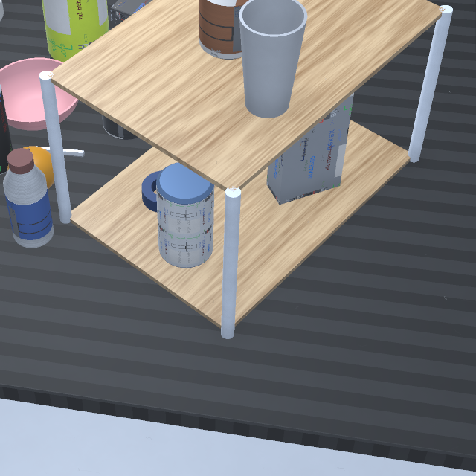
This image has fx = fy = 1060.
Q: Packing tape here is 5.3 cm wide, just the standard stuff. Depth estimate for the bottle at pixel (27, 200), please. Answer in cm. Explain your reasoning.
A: Physical span ≈ 4.9 cm
Endpoints: (7, 201), (48, 194)
Apparent span = √((48 − 7)² + (201 − 194)²) = 42 px
Distance from the camera = focal length × physical span ÷ apparent span = 1060 × 4.9 ÷ 42 = 123.7 cm
